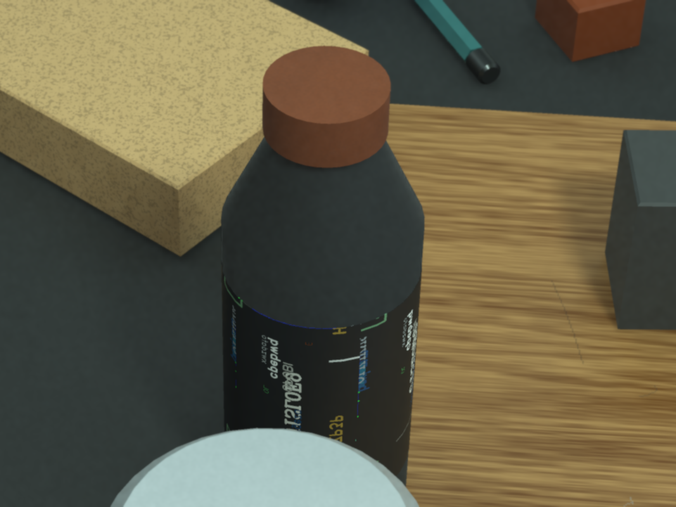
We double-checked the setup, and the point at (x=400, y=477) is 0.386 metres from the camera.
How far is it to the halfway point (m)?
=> 0.193
